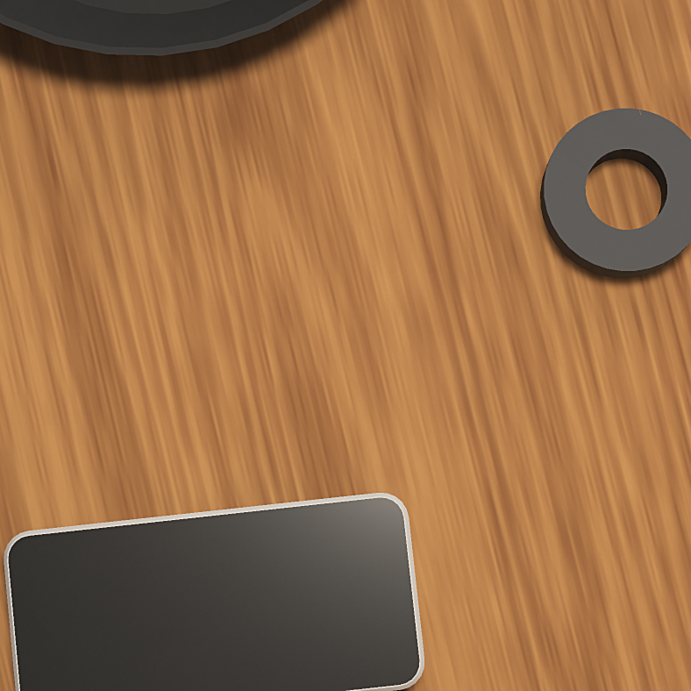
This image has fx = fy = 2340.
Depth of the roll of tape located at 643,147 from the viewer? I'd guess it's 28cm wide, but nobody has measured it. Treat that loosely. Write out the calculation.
Actual size: about 6.4 cm
Edge pixels: (559, 141), (688, 244)
Size in the image = sqrt((688 - 559)^2 + (244 - 141)^2) = 165 px
Distance from the camera = focal length * actual size / size in the image = 2340 * 6.4 / 165 = 90.8 cm
